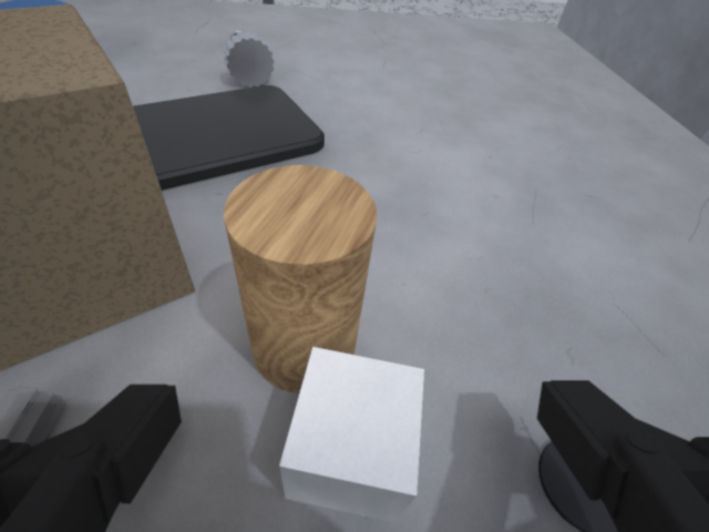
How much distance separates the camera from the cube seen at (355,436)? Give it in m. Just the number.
0.085
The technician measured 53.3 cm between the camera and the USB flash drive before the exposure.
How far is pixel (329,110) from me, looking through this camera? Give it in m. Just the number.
0.24
